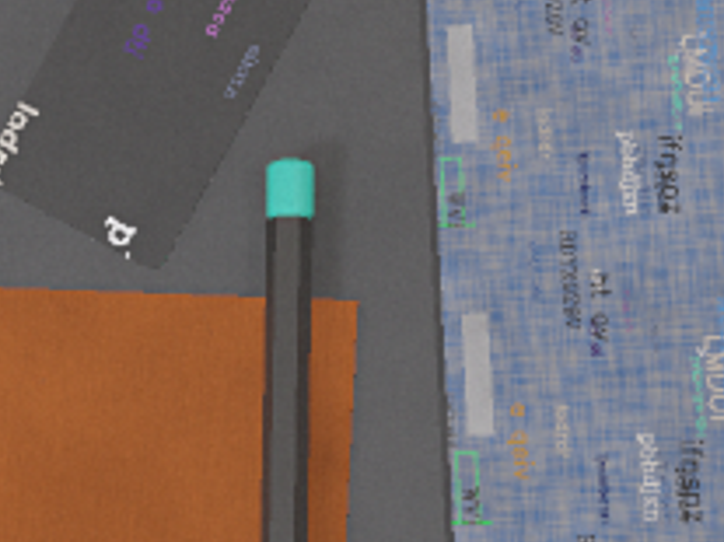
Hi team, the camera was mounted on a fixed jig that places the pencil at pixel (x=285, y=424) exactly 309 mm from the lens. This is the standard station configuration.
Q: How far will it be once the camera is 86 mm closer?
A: 223 mm
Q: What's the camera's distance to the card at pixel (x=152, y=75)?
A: around 334 mm
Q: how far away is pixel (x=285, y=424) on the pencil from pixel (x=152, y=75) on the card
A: around 95 mm
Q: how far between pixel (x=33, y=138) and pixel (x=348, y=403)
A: around 104 mm
